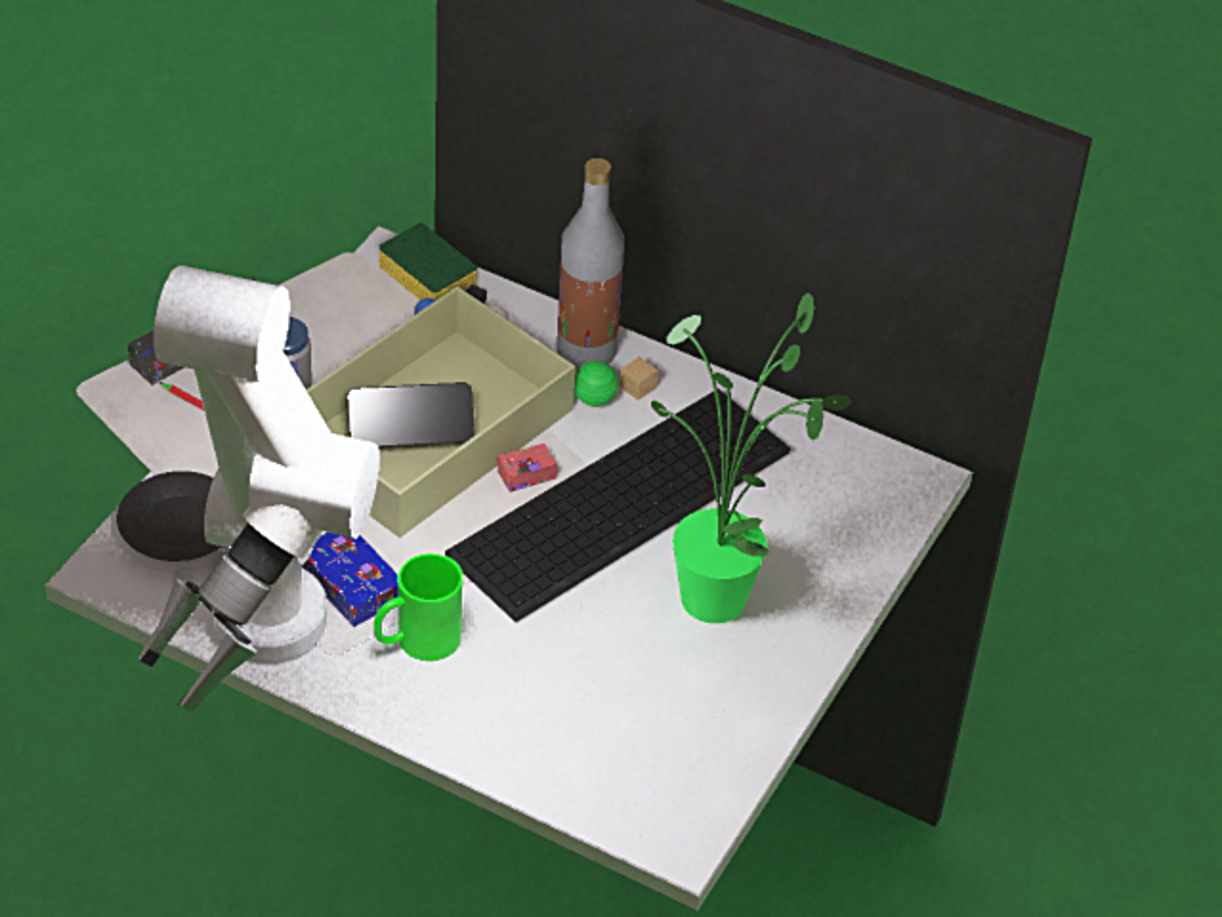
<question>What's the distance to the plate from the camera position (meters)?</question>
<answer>3.39 m</answer>
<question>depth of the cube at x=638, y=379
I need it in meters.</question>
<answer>3.55 m</answer>
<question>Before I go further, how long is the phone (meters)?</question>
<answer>0.15 m</answer>
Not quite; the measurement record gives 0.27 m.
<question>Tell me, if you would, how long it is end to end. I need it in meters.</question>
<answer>0.27 m</answer>
